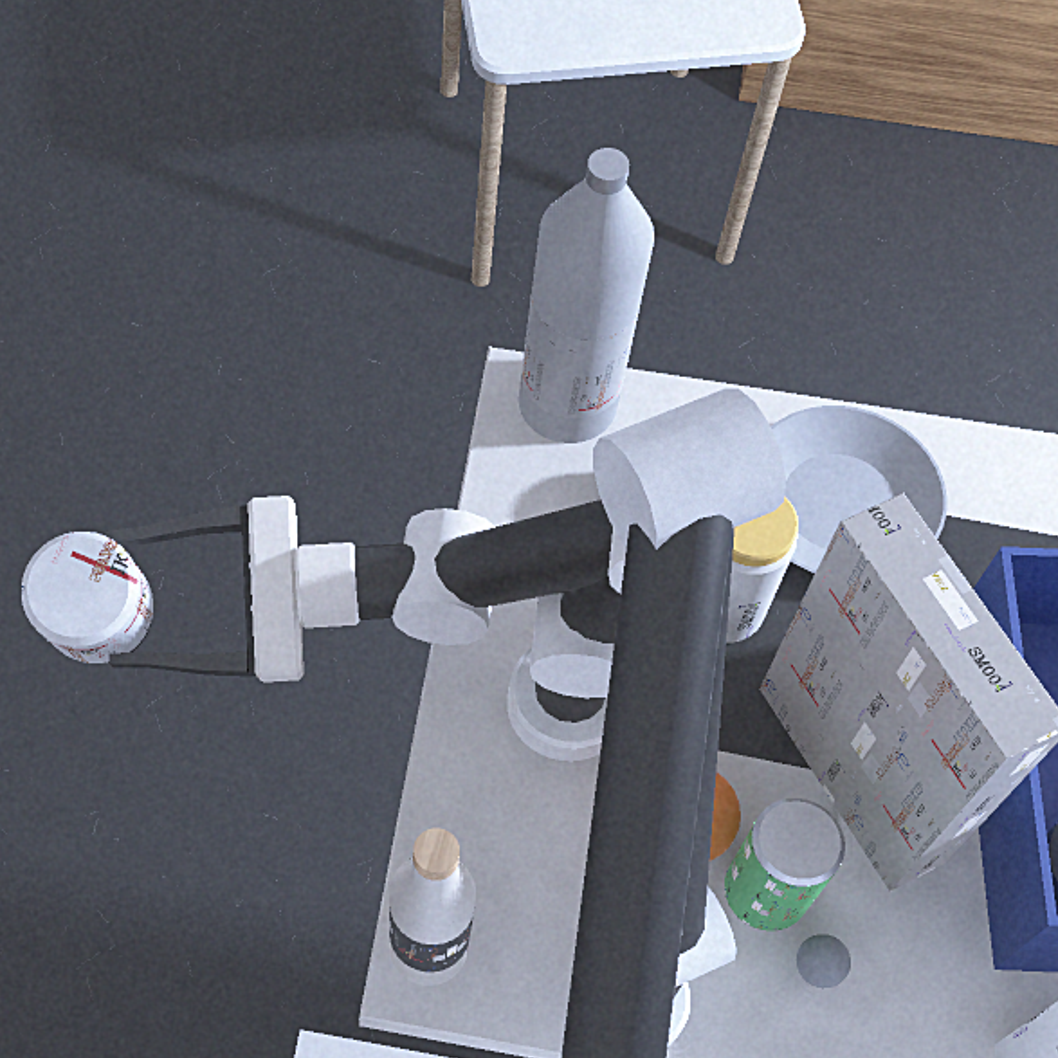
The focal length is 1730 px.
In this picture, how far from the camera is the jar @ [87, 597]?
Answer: Around 1.309 m
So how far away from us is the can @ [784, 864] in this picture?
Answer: Around 1.226 m
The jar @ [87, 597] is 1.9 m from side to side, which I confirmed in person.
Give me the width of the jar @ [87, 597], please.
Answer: 1.9 m can't be right. It looks like about 0.105 m.
